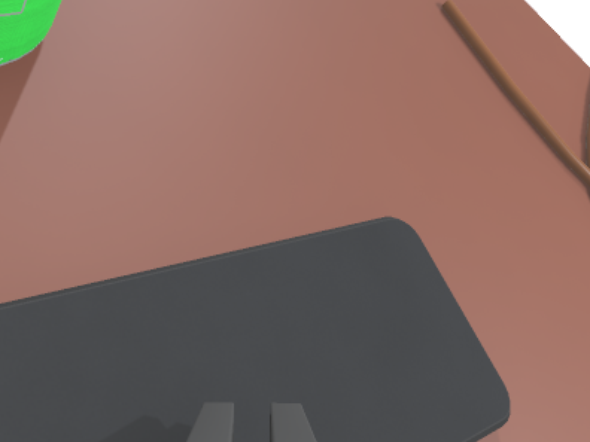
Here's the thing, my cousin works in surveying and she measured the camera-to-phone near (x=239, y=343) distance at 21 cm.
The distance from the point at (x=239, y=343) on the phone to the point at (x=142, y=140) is 7.9 cm.
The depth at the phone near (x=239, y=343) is 21 cm.
